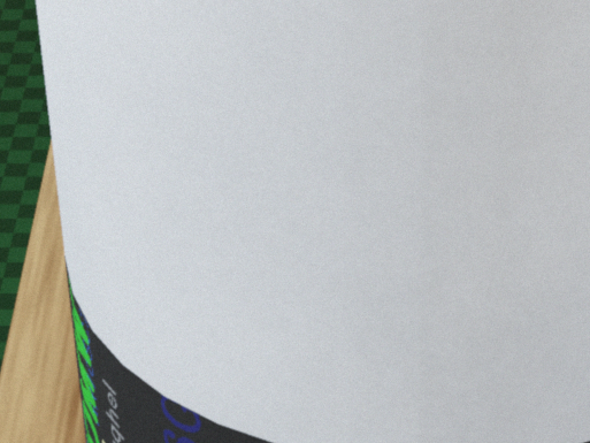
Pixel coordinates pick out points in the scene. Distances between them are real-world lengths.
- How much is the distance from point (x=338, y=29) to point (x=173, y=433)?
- about 63mm
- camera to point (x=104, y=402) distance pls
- about 253mm
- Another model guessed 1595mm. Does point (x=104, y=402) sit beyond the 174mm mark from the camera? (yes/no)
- yes
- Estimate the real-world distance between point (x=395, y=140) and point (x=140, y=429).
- about 60mm
